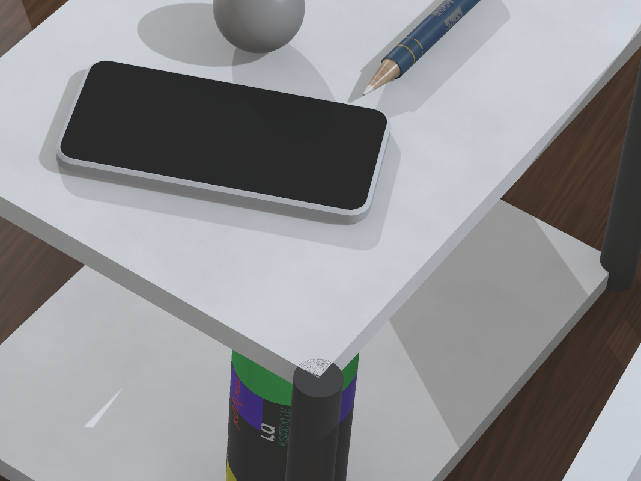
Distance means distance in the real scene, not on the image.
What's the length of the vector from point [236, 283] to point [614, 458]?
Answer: 0.24 metres
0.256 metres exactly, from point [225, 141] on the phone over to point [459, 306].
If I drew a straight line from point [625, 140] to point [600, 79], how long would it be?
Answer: 0.118 metres
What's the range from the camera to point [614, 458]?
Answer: 0.89 metres
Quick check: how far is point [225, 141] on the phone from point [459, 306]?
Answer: 0.256 metres
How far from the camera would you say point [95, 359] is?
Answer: 1.296 metres
